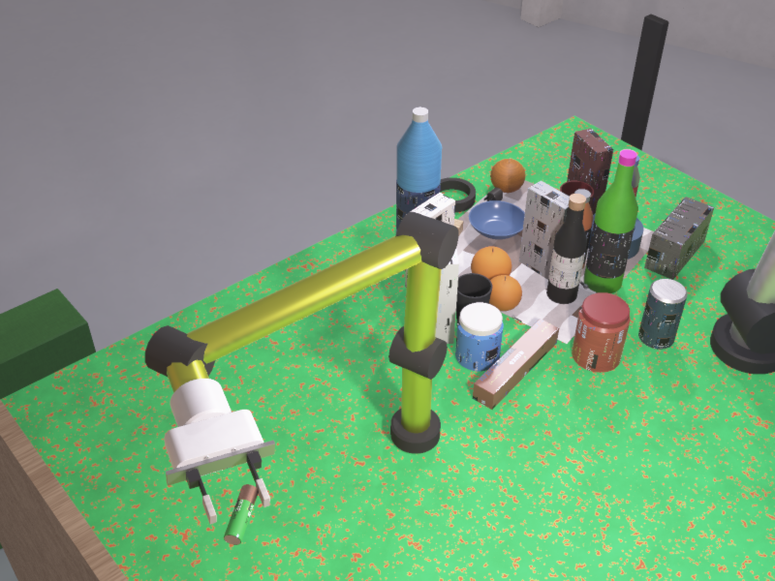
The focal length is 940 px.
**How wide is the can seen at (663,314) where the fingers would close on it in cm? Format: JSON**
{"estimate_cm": 6}

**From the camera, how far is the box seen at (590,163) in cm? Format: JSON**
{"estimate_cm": 194}

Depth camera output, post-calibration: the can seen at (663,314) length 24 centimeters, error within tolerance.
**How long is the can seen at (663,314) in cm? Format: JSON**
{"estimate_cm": 24}

